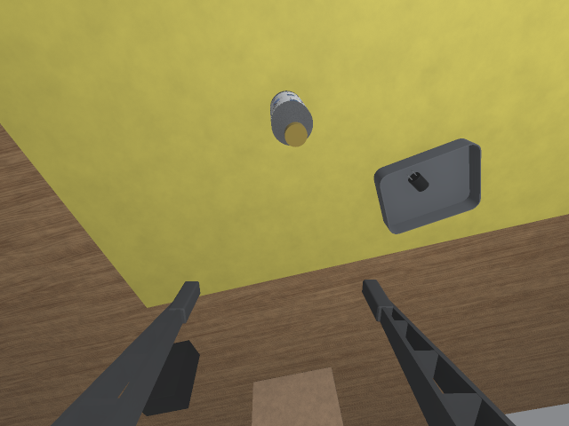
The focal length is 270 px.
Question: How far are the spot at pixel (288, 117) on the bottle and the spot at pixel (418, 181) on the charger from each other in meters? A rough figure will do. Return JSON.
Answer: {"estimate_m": 0.37}

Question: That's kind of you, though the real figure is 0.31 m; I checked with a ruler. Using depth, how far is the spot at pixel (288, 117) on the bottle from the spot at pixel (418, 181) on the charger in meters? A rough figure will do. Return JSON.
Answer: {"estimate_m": 0.31}

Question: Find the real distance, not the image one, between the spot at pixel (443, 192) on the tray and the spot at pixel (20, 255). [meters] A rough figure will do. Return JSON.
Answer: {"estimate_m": 1.98}

